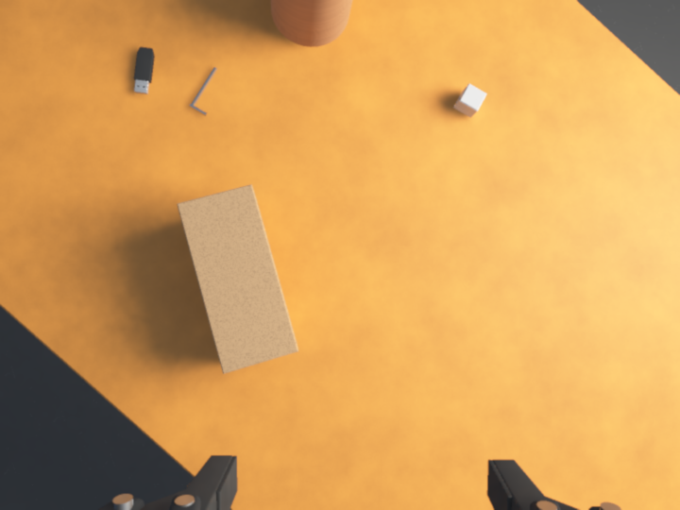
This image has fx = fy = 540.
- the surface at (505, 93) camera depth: 56 centimeters
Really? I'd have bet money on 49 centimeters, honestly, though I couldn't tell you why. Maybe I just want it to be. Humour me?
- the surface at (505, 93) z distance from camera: 56 centimeters
